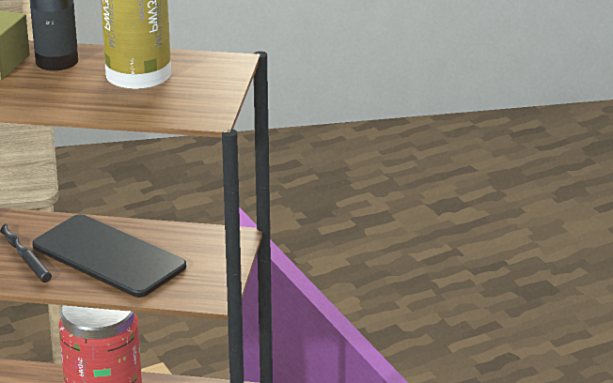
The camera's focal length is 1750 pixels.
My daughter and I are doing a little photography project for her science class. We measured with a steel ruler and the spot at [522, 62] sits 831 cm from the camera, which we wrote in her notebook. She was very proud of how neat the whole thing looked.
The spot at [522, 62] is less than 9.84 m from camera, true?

Yes.

